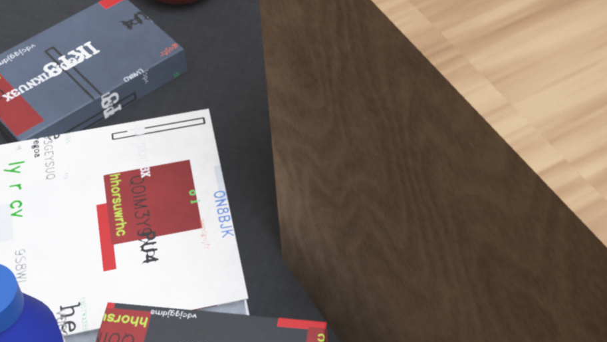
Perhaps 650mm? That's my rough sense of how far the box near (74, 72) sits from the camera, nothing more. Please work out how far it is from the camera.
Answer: 718mm
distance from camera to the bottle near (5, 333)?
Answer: 485mm
